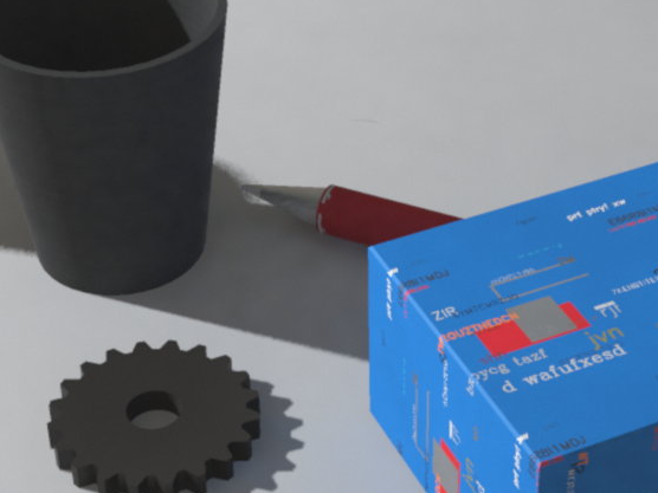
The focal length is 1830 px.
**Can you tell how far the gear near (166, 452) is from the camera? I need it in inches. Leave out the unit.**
20.2

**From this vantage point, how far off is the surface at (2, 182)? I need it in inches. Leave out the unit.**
24.9

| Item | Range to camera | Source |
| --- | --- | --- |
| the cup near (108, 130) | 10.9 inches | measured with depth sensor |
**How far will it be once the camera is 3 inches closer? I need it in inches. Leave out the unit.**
7.9

